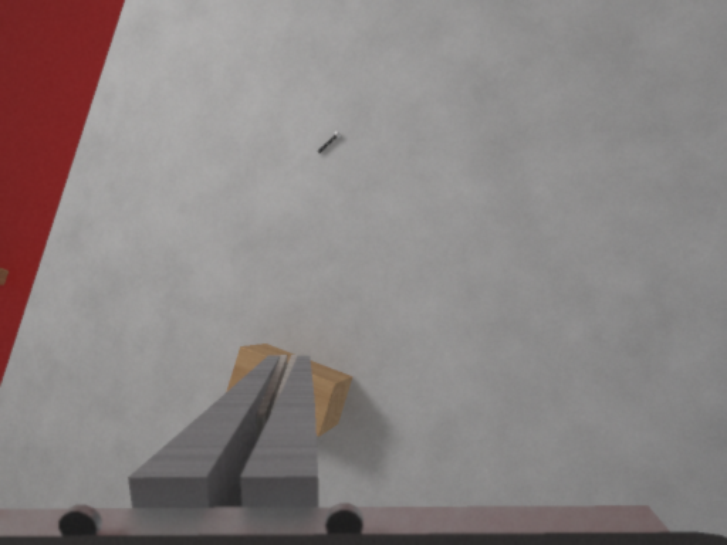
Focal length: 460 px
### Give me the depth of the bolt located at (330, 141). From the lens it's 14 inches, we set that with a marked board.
14 inches

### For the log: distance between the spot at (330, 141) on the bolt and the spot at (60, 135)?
about 54.7 inches

